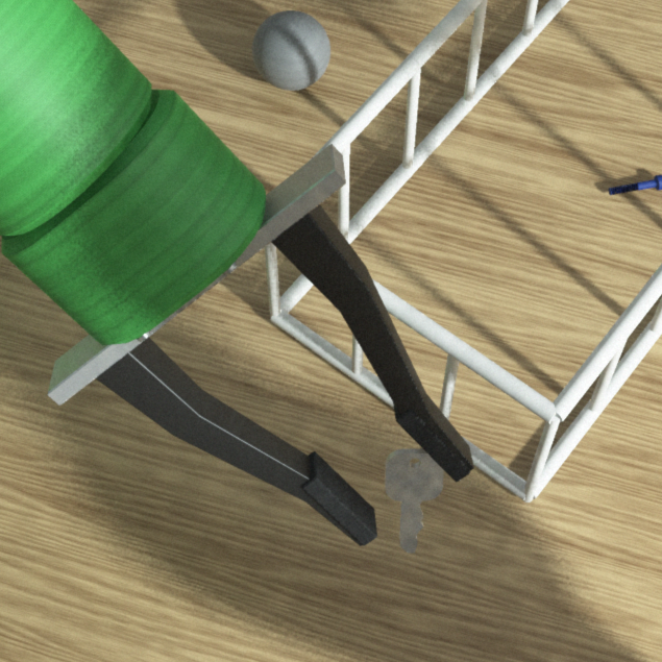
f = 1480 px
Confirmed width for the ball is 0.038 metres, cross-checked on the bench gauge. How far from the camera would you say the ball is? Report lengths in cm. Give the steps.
True size ≈ 3.8 cm (from the question)
Edges: (252, 50), (329, 50)
Size in pixels = 329 − 252 = 77 px
Depth = focal length × true size / size in pixels = 1480 × 3.8 / 77 = 73.0 cm
